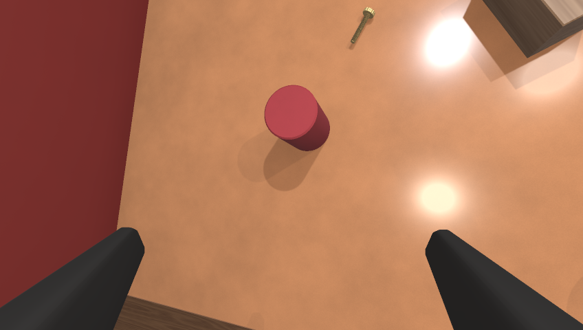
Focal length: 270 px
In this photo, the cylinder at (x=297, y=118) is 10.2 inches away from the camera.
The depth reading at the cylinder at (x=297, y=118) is 10.2 inches.
